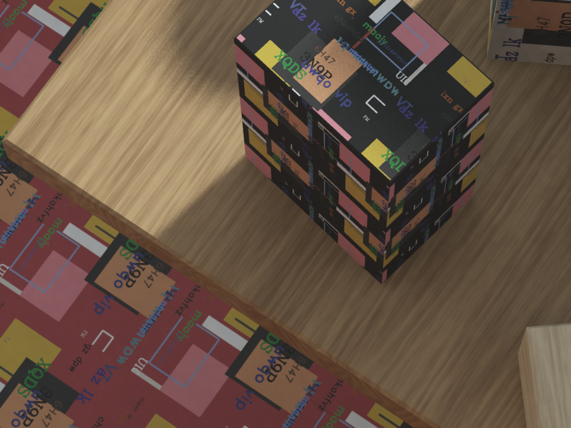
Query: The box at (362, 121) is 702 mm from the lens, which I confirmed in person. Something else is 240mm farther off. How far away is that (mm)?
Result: It works out to 942mm.
